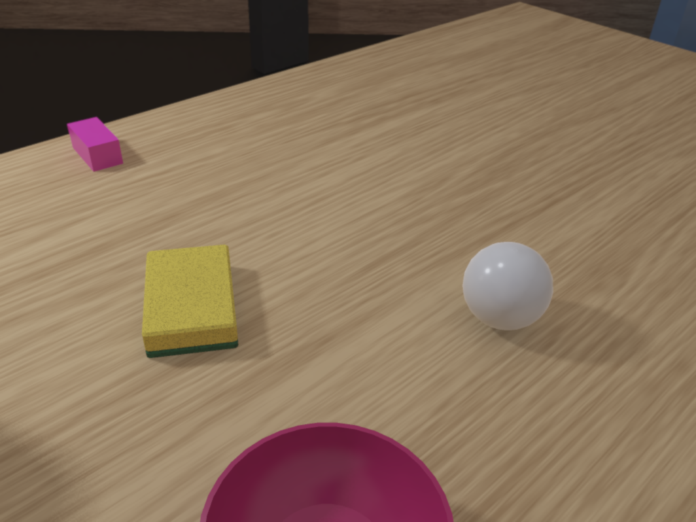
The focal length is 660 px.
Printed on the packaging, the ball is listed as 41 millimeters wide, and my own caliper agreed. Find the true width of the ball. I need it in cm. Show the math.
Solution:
Real size ≈ 4.1 cm (as stated)
No estimate is needed, so the answer is 4.1 cm.
